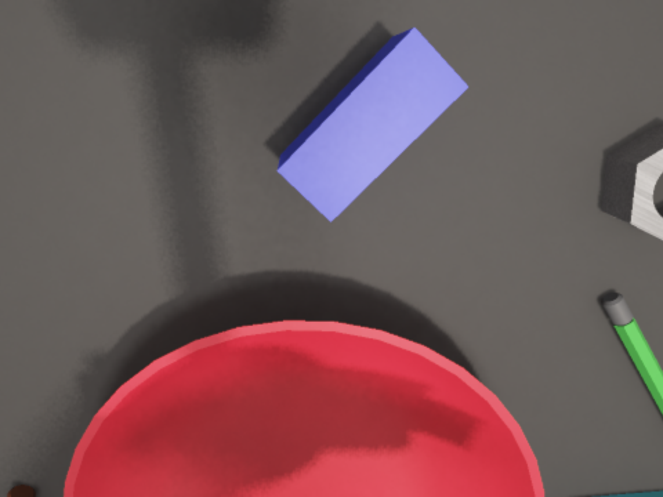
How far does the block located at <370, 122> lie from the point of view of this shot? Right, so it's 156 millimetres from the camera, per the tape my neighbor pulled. Along the camera's viewing axis, the block located at <370, 122> is 156 millimetres out.
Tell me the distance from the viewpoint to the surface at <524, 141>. The surface at <524, 141> sits 196 millimetres from the camera.
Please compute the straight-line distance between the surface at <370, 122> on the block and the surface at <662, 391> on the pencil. Going straight from the surface at <370, 122> on the block to the surface at <662, 391> on the pencil covers 165 millimetres.
